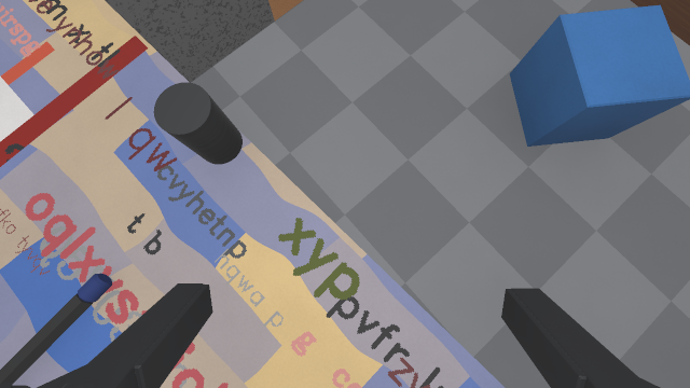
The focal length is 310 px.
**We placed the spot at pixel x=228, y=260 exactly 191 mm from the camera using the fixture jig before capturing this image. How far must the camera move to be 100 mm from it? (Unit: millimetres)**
91 mm

